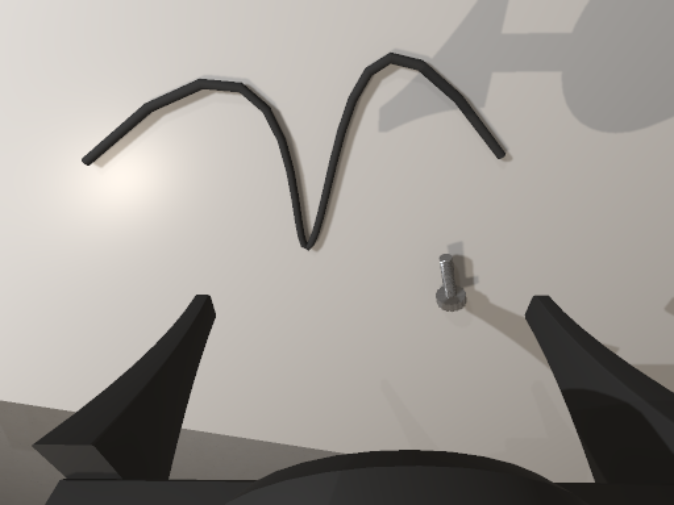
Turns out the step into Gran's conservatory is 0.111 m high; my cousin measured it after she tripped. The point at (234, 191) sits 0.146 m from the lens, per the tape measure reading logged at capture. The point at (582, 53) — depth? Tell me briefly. 0.116 m from the camera.
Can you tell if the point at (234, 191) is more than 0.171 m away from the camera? No.
